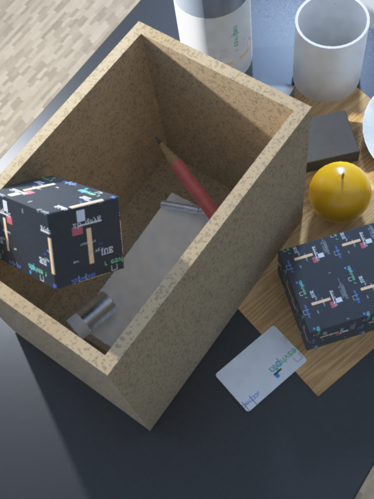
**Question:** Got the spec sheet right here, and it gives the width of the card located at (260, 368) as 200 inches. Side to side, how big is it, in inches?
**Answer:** That 200 inches doesn't fit this picture. I'd estimate 2.1 inches.

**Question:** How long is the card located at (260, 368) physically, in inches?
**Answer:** 3.4 inches

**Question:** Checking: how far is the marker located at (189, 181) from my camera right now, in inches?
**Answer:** 30.4 inches

